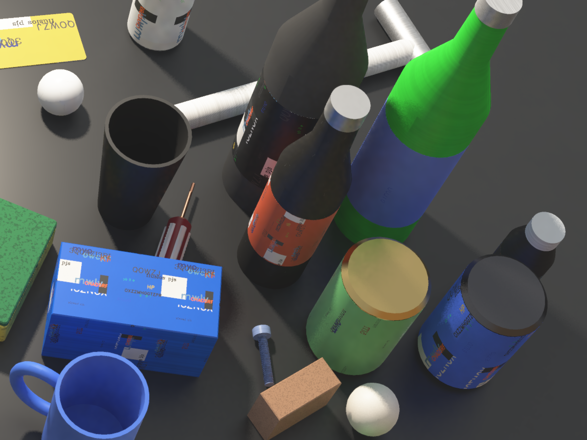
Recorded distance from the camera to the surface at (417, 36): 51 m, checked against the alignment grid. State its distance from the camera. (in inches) About 50.7 in, going by the photo. Is 51 m a typo?
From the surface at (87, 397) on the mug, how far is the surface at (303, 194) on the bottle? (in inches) roughly 8.9 in
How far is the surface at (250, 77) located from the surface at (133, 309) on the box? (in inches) roughly 12.7 in
